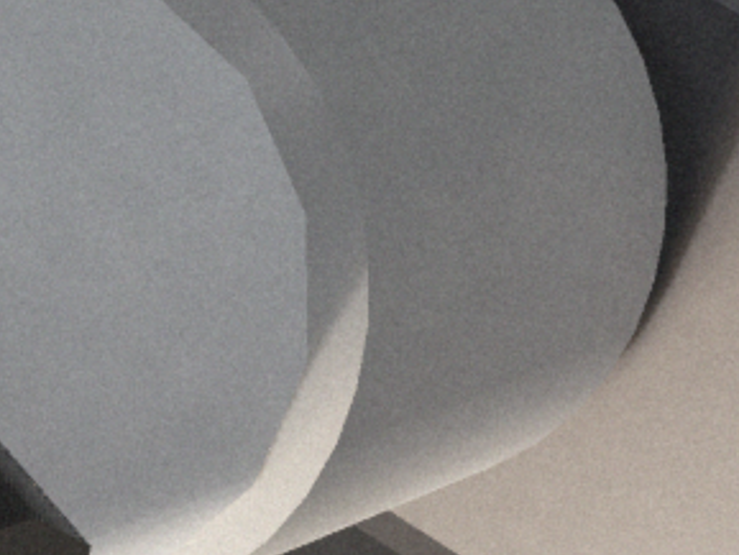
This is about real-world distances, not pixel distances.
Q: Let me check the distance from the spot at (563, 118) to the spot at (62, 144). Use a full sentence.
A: The 3D distance between the spot at (563, 118) and the spot at (62, 144) comes to 2.3 inches.
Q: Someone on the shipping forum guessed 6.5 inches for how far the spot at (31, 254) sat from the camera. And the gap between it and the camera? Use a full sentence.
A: The camera sees the spot at (31, 254) at a depth of 11.8 inches.
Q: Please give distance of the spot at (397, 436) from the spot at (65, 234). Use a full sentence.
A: Measured point to point, the spot at (397, 436) and the spot at (65, 234) are 1.8 inches apart.
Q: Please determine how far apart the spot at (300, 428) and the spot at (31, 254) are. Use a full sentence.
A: In the real scene, the spot at (300, 428) and the spot at (31, 254) are separated by 1.4 inches, point to point.
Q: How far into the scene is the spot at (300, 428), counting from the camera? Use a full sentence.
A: The spot at (300, 428) has a depth from the camera of 13.1 inches.
